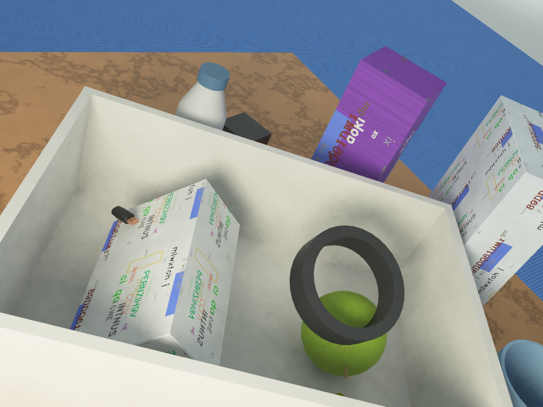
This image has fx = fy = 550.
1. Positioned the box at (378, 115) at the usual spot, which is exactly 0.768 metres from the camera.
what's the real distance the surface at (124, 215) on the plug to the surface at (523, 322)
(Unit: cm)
66.2 cm
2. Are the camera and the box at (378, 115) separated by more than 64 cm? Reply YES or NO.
YES
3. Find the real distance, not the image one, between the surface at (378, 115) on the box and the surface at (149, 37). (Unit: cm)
321.8 cm
